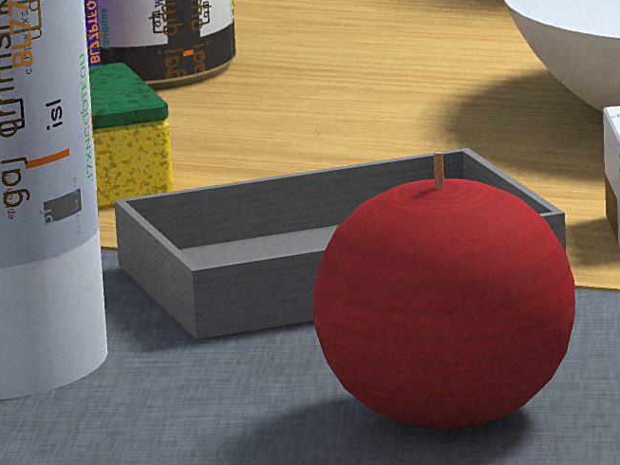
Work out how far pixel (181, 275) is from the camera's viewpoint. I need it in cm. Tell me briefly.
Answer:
The depth of pixel (181, 275) is 115.3 centimeters.
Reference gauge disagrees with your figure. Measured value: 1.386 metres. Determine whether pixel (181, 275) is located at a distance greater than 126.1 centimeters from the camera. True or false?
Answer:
true
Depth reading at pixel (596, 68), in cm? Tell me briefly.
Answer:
The camera is separated from pixel (596, 68) by 155.7 centimeters.
